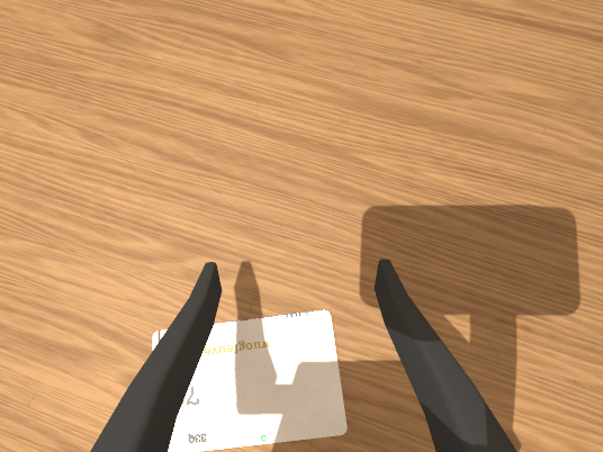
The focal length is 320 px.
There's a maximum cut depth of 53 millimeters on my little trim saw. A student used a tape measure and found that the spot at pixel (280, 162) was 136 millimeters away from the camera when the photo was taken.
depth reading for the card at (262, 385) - 120 millimeters
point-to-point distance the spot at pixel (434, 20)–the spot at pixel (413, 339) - 140 millimeters
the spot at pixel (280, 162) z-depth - 136 millimeters
